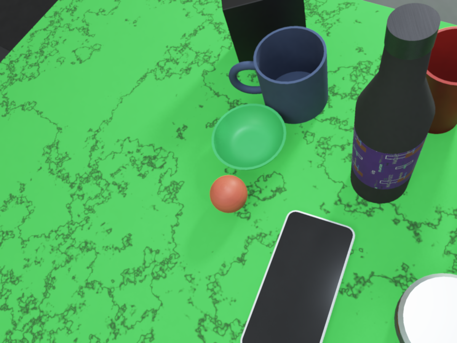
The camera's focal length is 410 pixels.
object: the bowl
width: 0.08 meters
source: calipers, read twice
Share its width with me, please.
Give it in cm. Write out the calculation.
Physical size: about 8.0 cm (your figure)
Answer: 8.0 cm
